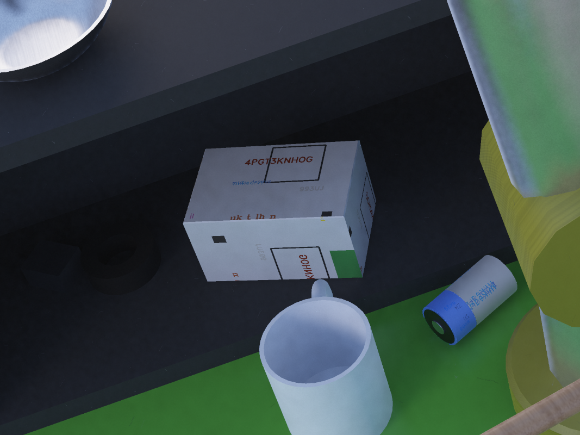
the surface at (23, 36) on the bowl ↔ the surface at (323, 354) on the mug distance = 29.4 centimeters
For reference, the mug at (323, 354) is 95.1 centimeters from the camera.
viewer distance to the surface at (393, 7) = 82.2 centimeters
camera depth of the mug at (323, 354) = 95.1 centimeters
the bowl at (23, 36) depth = 88.6 centimeters
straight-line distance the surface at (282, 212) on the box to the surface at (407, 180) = 13 centimeters
